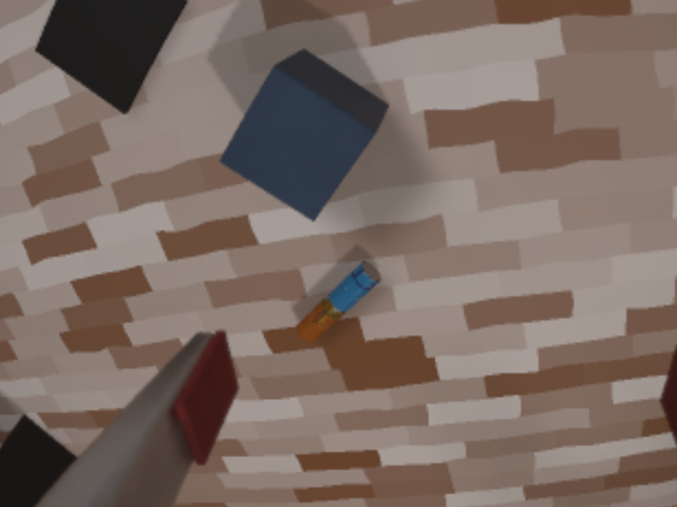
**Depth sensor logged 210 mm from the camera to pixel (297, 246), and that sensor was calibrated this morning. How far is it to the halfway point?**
105 mm

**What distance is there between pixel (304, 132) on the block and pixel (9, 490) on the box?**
around 248 mm

